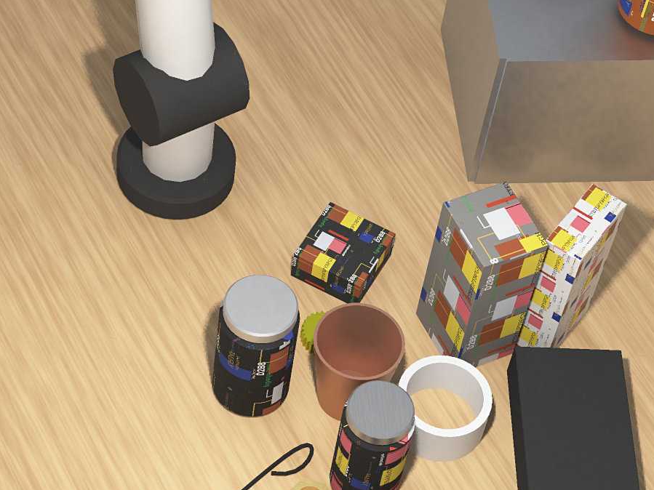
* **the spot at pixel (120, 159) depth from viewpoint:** 2 metres
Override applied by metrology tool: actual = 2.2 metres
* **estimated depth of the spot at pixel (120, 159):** 2.2 metres
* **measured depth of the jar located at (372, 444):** 1.9 metres
